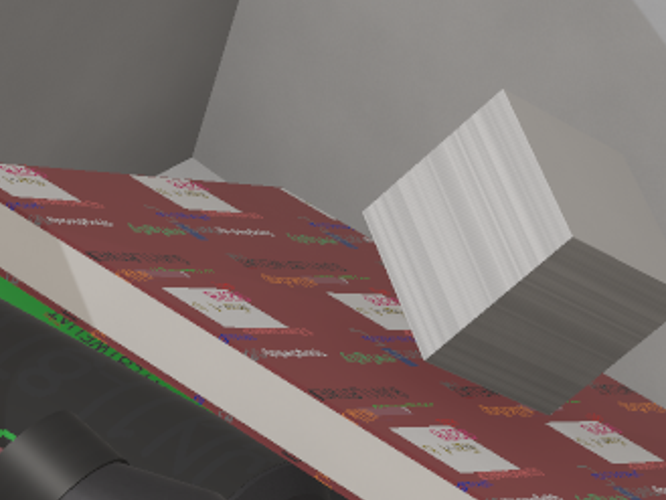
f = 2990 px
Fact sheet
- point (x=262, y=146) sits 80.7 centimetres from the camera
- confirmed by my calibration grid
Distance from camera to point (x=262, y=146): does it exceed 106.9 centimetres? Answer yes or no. No.
